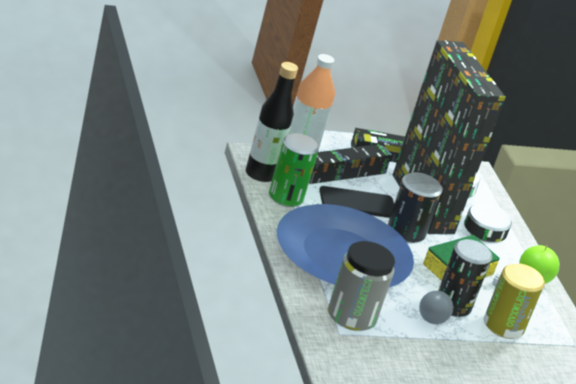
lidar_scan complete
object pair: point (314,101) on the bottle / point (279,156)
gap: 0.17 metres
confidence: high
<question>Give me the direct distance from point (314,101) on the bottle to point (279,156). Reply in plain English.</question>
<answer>It comes to 0.17 metres.</answer>
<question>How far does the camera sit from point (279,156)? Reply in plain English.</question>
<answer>The camera is 2.99 metres from point (279,156).</answer>
